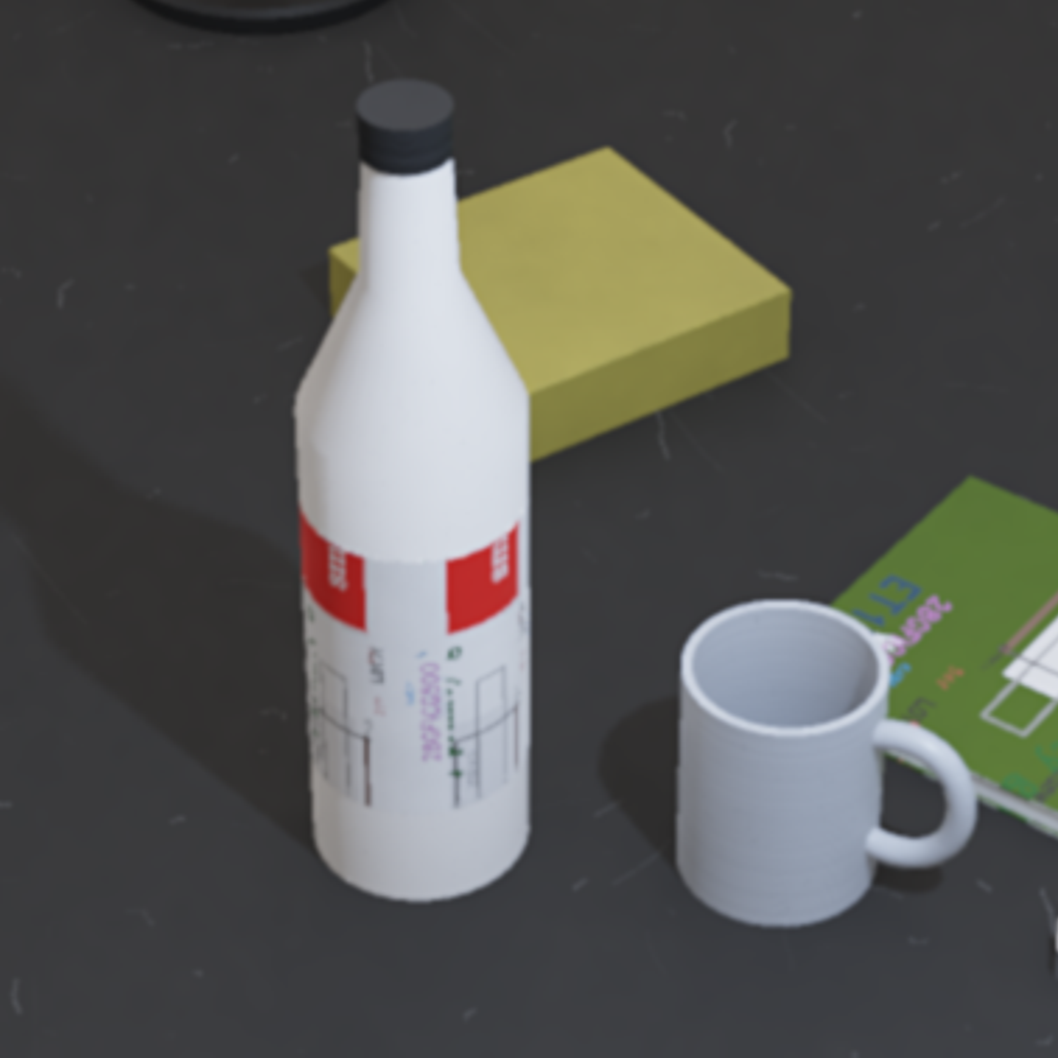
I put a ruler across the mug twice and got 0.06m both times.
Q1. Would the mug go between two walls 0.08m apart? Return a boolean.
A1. True

